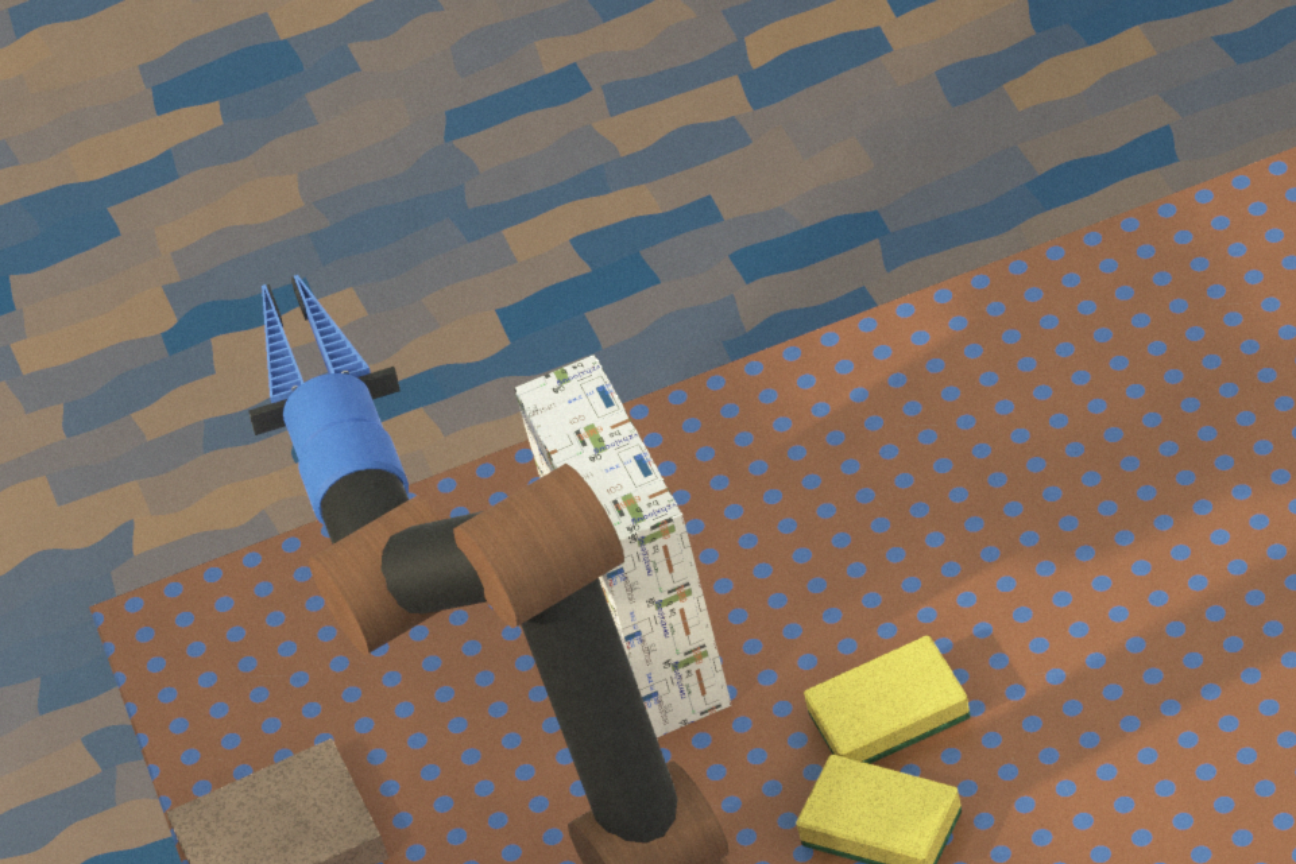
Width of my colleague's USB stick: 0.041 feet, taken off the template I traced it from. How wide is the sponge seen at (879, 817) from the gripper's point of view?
0.2 feet
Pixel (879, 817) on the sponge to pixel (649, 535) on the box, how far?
0.8 feet
